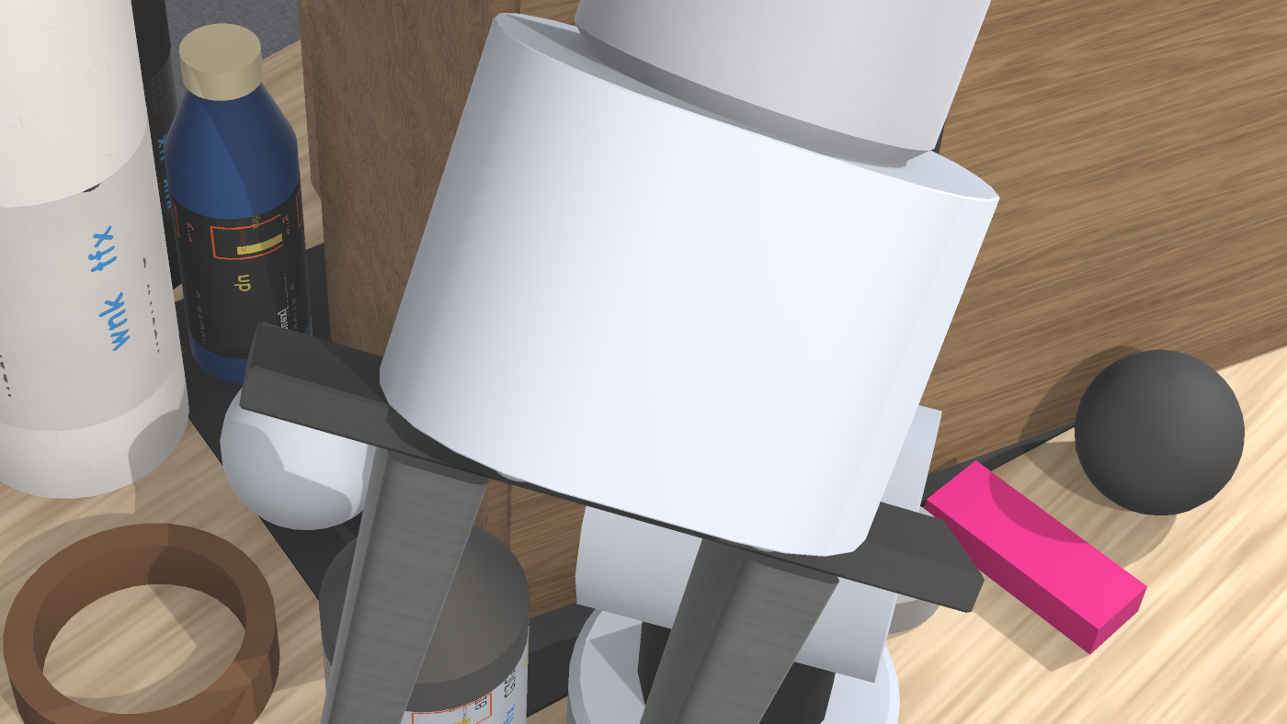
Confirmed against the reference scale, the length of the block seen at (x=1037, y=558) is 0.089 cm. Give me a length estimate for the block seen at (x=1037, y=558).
I think there's been a mix-up: it looks like 0.089 metres, not 0.089 cm.
